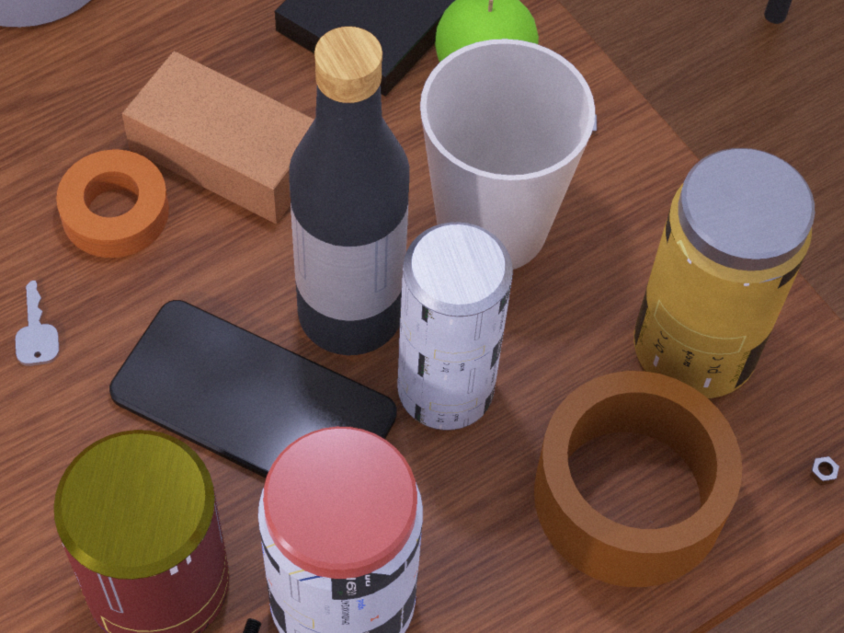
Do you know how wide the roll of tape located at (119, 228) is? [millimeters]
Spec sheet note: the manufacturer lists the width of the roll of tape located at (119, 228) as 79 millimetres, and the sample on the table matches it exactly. 79
